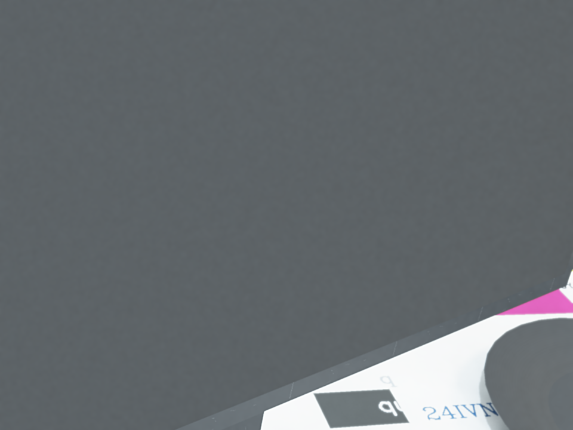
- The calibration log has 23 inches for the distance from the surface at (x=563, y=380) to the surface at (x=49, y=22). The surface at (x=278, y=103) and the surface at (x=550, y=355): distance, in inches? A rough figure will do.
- 20 inches
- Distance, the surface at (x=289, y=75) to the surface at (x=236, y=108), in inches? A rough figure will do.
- 1 inch
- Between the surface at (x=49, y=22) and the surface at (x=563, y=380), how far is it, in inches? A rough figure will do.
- 23 inches
